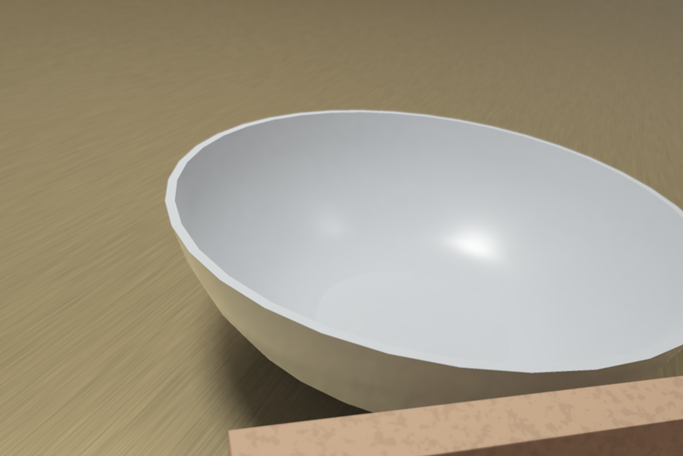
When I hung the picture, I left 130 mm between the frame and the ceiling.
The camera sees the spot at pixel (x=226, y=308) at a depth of 174 mm.
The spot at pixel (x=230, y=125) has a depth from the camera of 453 mm.
